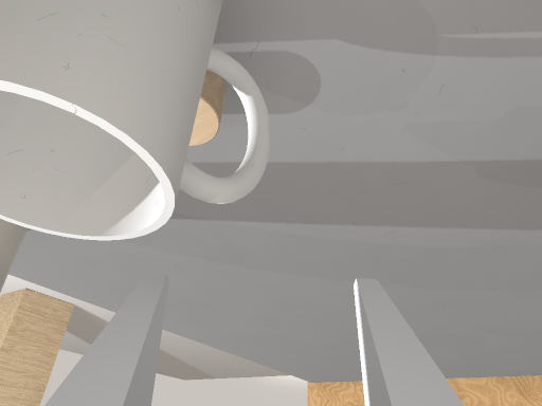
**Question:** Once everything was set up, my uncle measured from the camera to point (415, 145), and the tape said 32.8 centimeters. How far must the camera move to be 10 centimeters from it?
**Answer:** 22.8 centimeters

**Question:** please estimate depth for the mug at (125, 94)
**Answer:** approximately 12.3 centimeters

